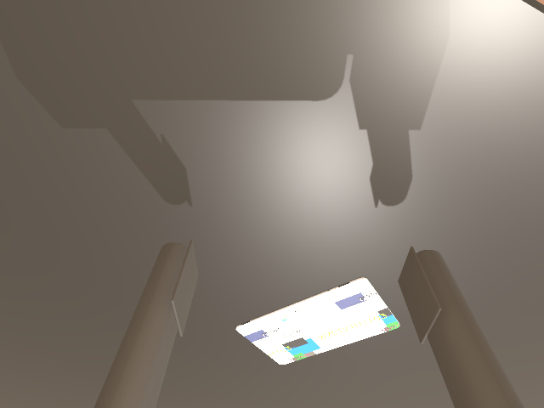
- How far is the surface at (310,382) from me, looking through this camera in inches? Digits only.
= 9.5
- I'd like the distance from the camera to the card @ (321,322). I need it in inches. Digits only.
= 7.7
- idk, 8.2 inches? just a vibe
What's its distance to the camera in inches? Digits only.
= 7.7
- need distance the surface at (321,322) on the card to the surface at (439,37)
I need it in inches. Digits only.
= 6.1
